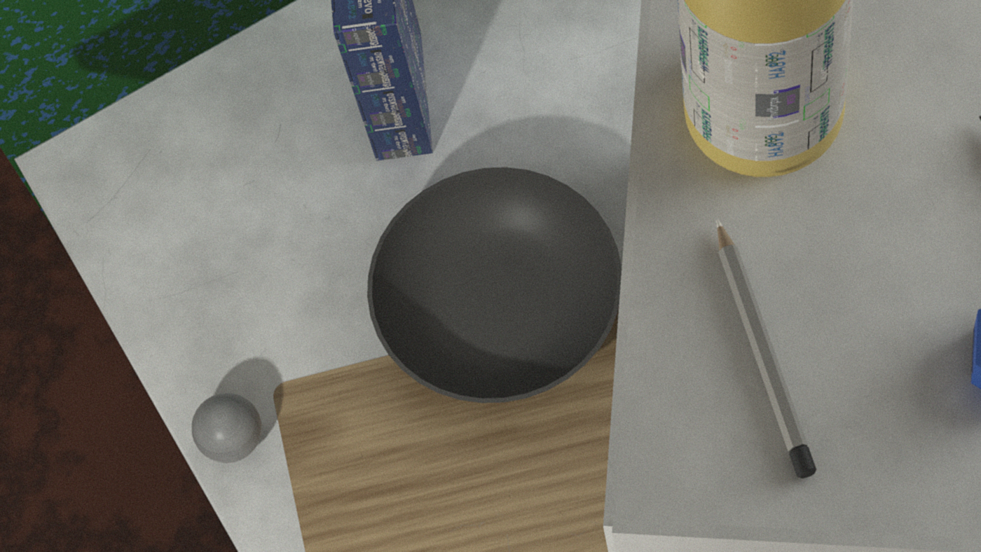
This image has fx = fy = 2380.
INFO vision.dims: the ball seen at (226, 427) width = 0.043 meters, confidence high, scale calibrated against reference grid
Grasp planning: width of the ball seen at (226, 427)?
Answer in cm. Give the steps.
Physical size: about 4.3 cm (your figure)
So the width is 4.3 cm.
